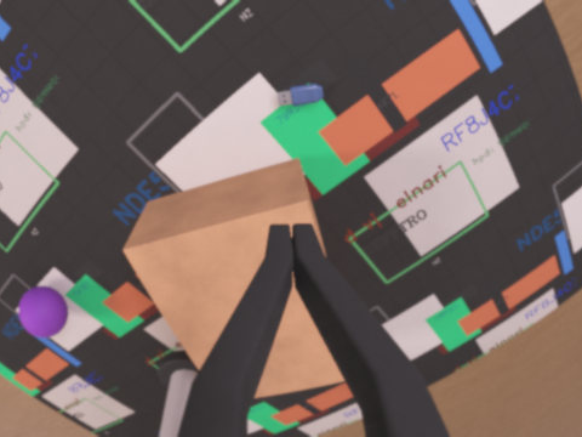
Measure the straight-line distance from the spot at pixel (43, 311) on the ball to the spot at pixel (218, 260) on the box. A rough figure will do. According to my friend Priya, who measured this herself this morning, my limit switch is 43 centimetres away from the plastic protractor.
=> Roughly 25 centimetres.
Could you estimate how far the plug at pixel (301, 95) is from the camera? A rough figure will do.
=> Roughly 33 centimetres.
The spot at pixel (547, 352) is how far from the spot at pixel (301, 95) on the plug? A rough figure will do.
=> Roughly 217 centimetres.
